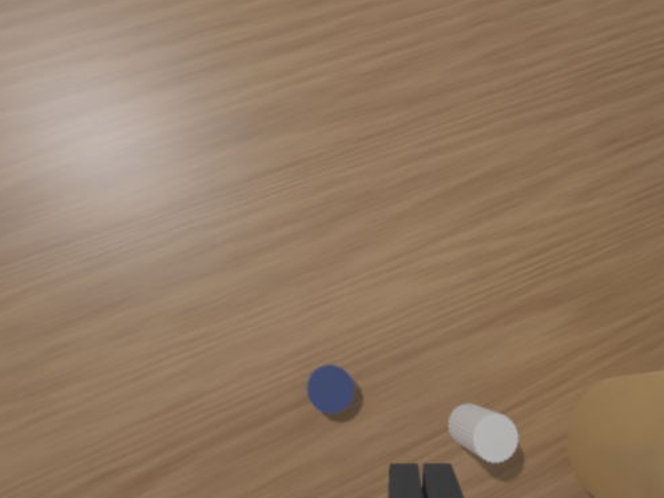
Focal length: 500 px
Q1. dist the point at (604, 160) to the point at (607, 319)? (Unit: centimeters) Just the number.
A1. 8.2

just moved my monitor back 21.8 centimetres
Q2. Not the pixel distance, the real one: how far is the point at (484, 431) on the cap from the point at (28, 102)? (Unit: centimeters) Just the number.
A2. 23.8

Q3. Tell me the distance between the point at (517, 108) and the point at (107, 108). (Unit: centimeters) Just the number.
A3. 19.4

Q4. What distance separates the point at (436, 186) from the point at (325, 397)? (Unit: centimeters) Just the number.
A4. 11.1

